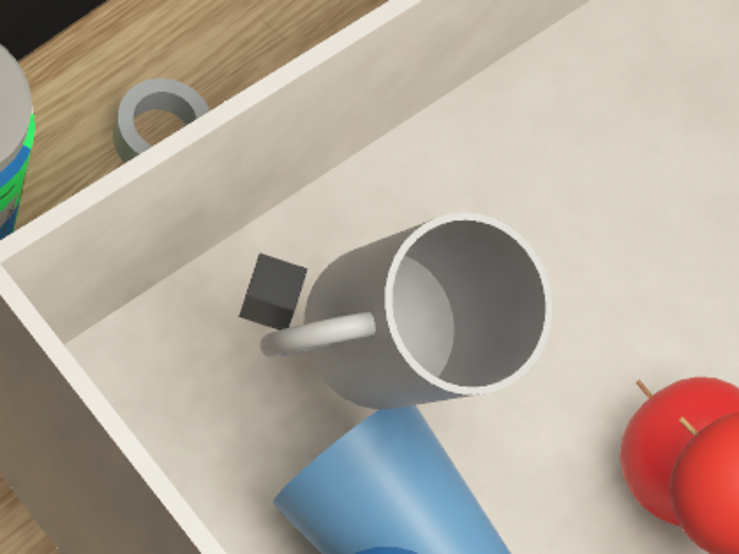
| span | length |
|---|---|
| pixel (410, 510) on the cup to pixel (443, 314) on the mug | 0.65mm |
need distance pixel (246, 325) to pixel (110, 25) around 176mm
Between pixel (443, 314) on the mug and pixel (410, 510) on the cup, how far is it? 0.65mm can't be right. It looks like about 90mm.
